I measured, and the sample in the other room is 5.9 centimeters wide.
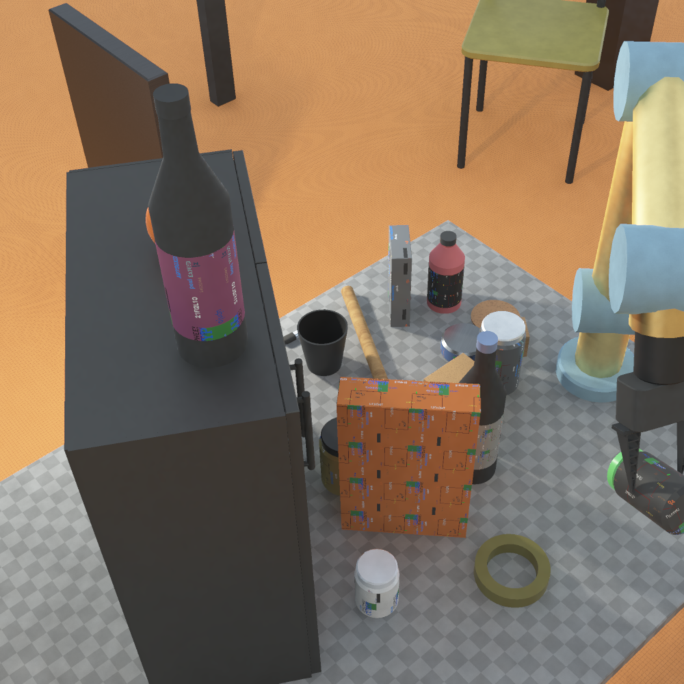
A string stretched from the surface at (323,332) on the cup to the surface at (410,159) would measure 185.7 centimeters.
